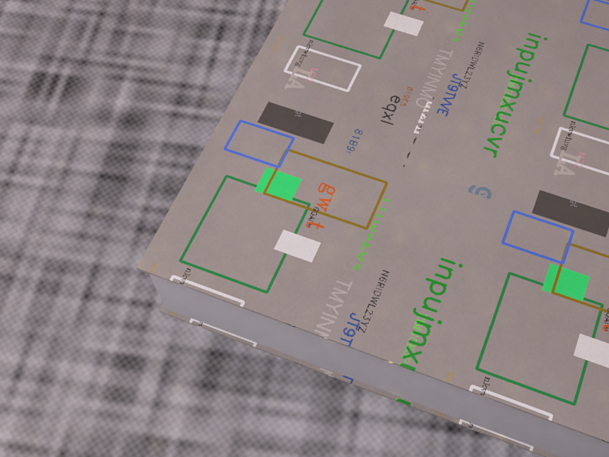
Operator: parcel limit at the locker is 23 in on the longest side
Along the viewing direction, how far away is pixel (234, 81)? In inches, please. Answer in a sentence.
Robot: It's roughly 13.4 in from the lens.
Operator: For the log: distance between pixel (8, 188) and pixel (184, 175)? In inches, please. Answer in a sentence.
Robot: It comes to 2.4 in.
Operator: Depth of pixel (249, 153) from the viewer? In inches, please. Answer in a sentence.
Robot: That's 11.2 in.
